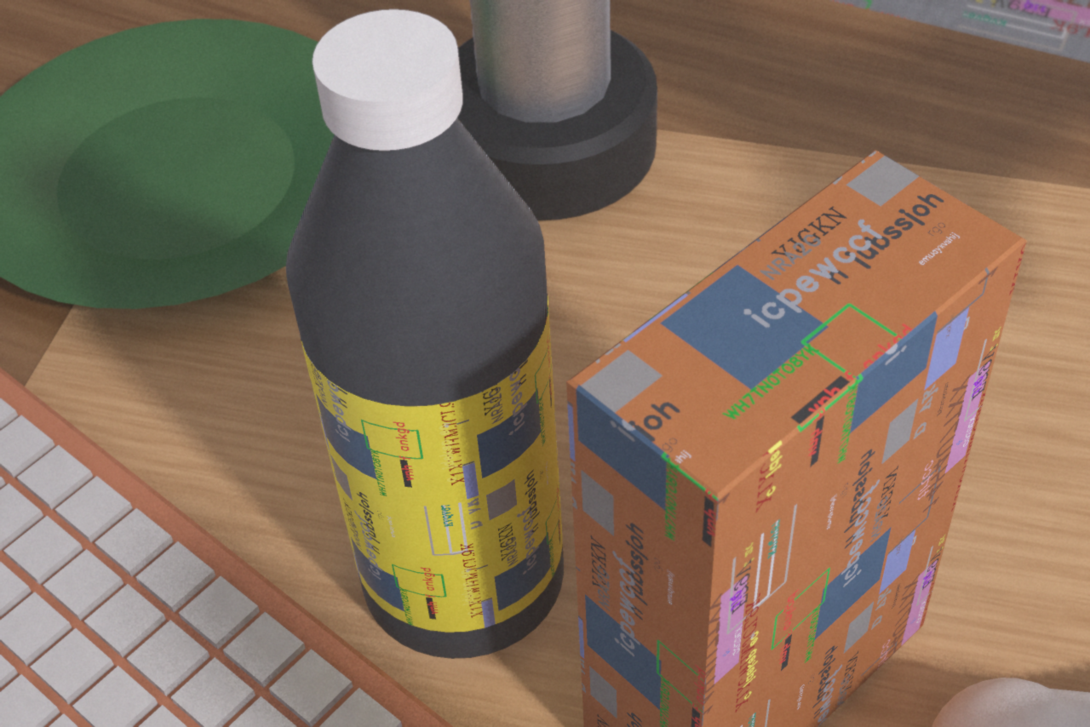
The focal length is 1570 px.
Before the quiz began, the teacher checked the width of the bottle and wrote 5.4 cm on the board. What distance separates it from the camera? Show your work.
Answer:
Actual span ≈ 5.4 cm (your figure)
Edges: (306, 362), (548, 305)
Span in the image = √((548 - 306)² + (362 - 305)²) = 249 px
Depth = focal length × actual span / span in the image = 1570 × 5.4 / 249 = 34.0 cm
